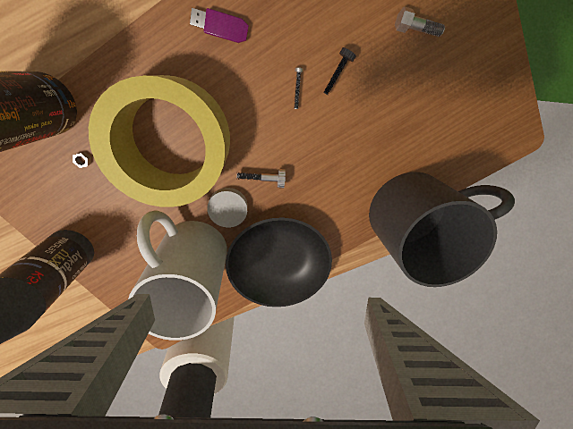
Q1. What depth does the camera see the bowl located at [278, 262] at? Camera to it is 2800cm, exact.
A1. It looks closer to 35.9cm, so I'd double-check that 2800cm.

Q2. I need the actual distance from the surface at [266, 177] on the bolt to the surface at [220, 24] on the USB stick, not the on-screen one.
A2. 13.6cm.

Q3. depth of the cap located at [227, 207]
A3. 31.7cm.

